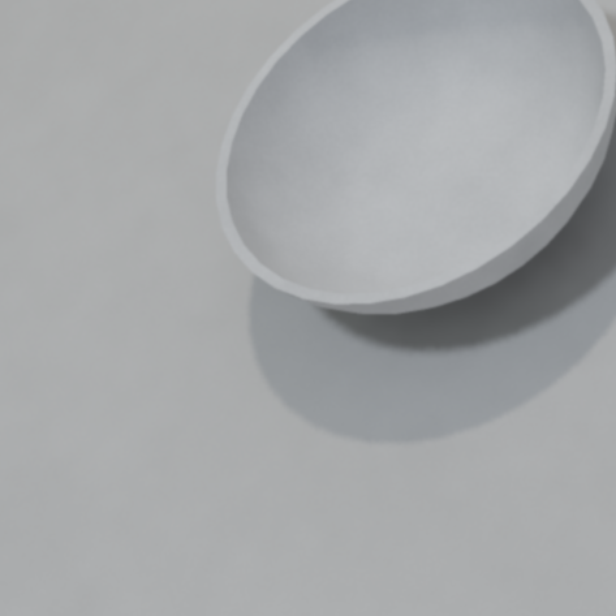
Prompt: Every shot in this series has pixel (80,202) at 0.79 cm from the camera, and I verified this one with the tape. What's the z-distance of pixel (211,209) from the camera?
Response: 0.765 m

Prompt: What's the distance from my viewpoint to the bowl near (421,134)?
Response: 0.739 m

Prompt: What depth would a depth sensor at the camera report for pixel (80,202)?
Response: That 0.79 cm doesn't fit this picture. I'd estimate 0.79 m.

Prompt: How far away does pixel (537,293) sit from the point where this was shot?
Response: 0.696 m

